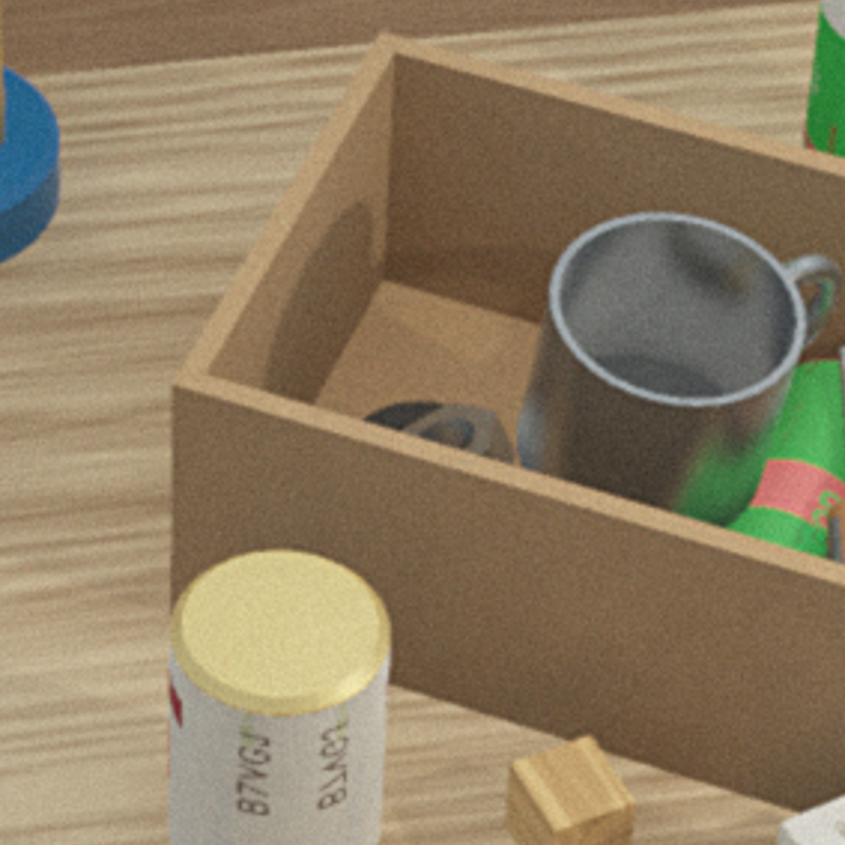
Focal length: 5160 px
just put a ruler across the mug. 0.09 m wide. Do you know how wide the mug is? 0.09 m
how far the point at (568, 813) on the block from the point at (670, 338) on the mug approximately 0.2 m
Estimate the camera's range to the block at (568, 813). approximately 1.79 m
